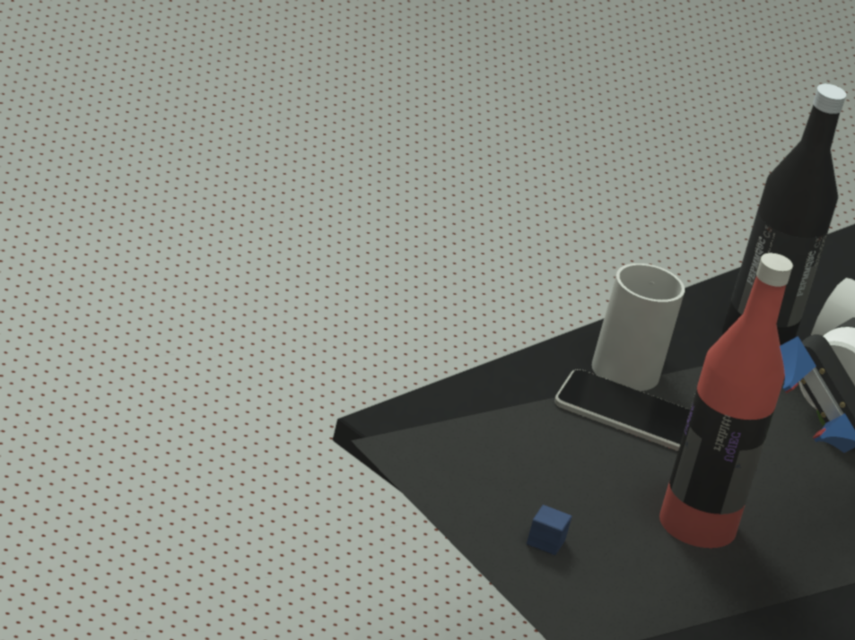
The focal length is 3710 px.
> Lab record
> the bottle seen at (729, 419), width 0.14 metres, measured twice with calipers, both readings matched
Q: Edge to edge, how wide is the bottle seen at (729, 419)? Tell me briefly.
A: From what you told me, 0.14 metres.
